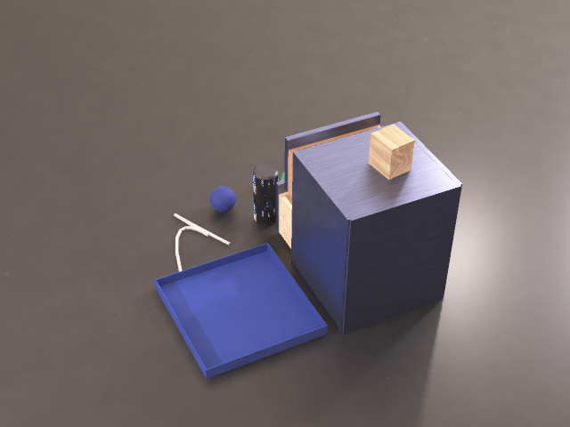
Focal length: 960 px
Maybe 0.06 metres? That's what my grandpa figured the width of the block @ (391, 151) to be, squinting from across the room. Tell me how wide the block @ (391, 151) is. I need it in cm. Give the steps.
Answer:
Distance from the camera ≈ 173.4 cm
Edges: (370, 150), (412, 154)
Size in pixels = √((412 - 370)² + (154 - 150)²) = 42 px
Real size = distance from the camera · size in pixels / focal length = 173.4 · 42 / 960 = 7.6 cm
